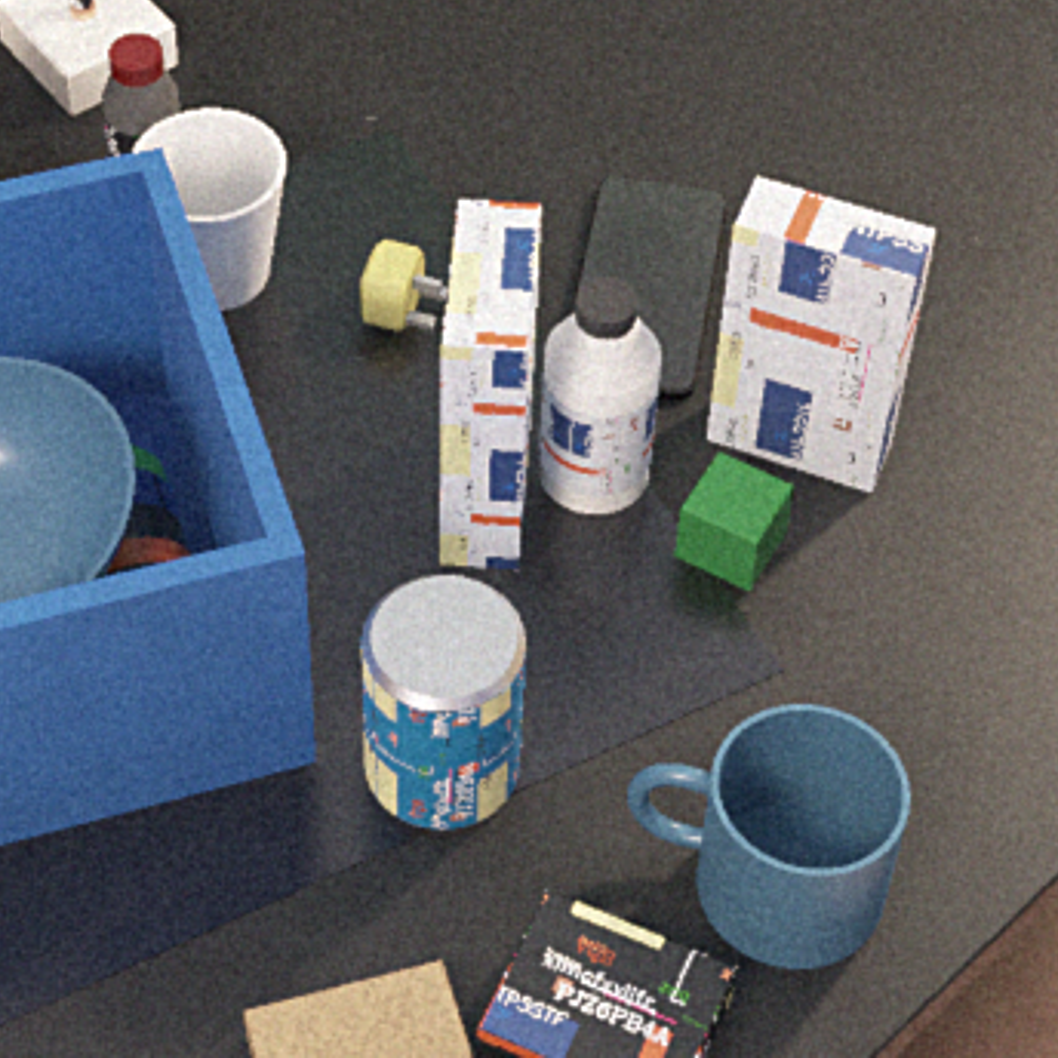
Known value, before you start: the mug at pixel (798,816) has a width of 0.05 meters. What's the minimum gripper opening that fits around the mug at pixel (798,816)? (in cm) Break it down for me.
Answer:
Physical size ≈ 5.0 cm (given)
So the width is 5.0 cm.
